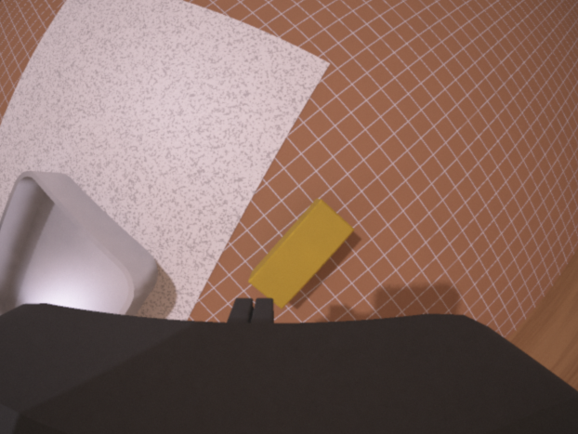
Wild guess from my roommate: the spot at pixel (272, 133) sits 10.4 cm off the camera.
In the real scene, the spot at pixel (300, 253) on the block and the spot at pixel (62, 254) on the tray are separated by 24.3 cm, point to point.
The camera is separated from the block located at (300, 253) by 22.2 cm.
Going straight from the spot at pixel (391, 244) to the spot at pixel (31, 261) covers 38.2 cm.
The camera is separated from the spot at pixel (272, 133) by 24.7 cm.
